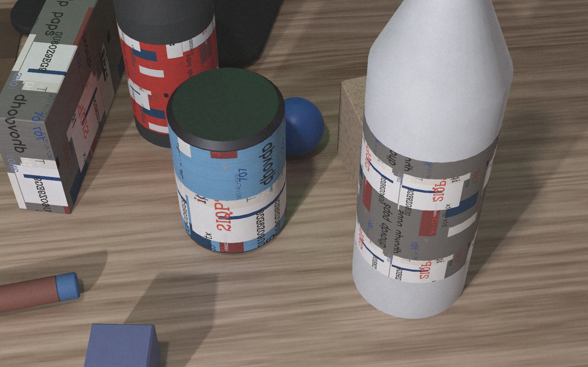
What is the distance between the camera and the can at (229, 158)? 22.4 inches
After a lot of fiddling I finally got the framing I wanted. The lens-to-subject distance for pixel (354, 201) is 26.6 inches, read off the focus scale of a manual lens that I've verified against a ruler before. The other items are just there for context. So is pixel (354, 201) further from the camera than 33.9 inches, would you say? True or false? false
